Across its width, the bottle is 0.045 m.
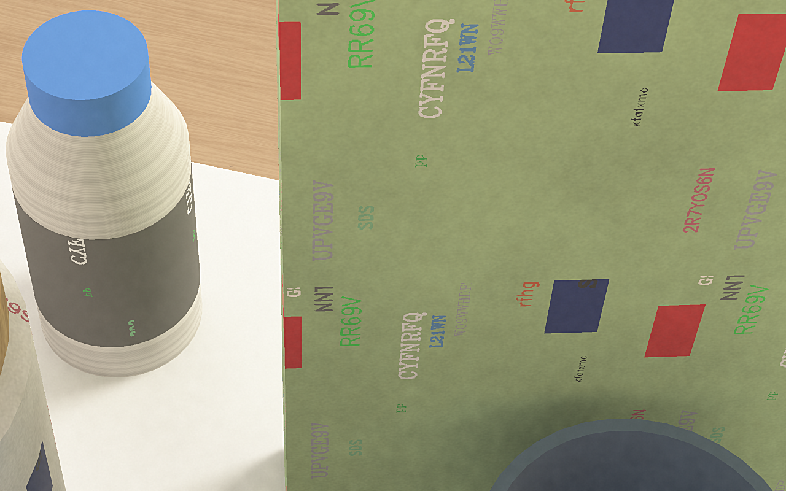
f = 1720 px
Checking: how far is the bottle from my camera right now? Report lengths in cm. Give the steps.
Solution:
Physical span ≈ 4.5 cm (as stated)
Edge pixels: (17, 210), (192, 176)
Span in pixels = √((192 - 17)² + (210 - 176)²) = 178 px
Distance from the camera = focal length × physical span / span in pixels = 1720 × 4.5 / 178 = 43.5 cm
